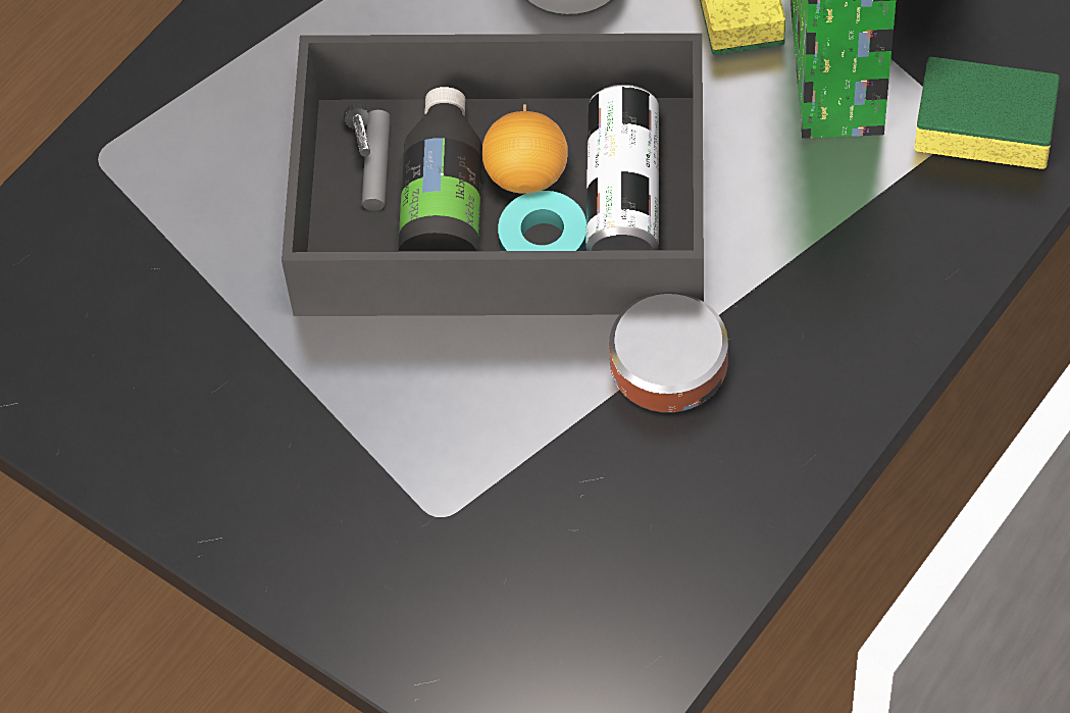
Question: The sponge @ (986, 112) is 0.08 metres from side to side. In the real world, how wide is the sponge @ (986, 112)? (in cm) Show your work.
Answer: Actual size = 8.0 cm (given)
There's nothing to calculate: the width is 8.0 cm.
